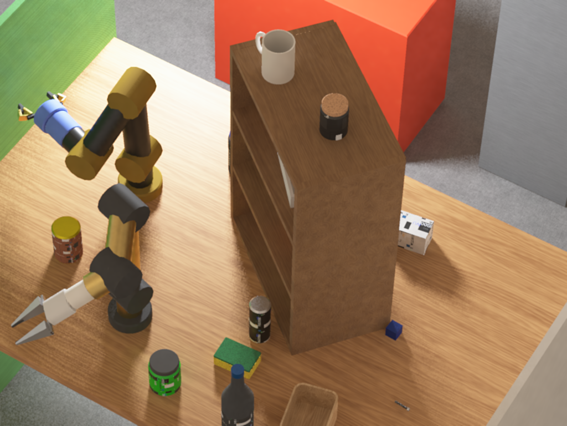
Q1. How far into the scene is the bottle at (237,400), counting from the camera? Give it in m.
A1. The camera is separated from the bottle at (237,400) by 4.72 m.

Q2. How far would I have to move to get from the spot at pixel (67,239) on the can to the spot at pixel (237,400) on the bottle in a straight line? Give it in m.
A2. A straight line from the spot at pixel (67,239) on the can to the spot at pixel (237,400) on the bottle would be 0.7 m long.

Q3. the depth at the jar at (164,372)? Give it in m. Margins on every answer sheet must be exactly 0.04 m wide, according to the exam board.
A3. Relative to the camera, the jar at (164,372) sits at a depth of 4.9 m.

